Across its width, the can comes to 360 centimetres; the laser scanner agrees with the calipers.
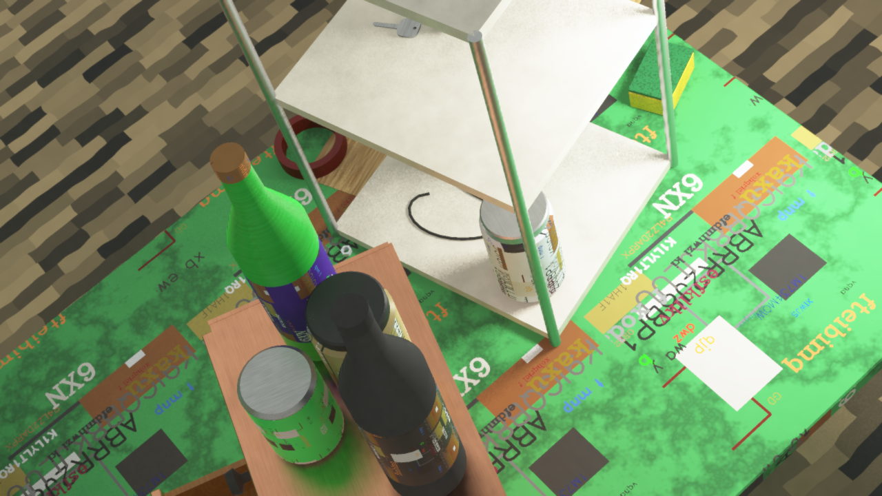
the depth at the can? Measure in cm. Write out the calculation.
360 centimetres can't be right, so I'll go by the picture.
Actual span: about 7.1 cm
Endpoints: (258, 428), (324, 381)
Apparent span = sqrt((324 - 258)^2 + (428 - 381)^2) = 81 px
Focal length: about 1470 px
Depth = focal length * actual span / apparent span = 1470 * 7.1 / 81 = 128.9 cm
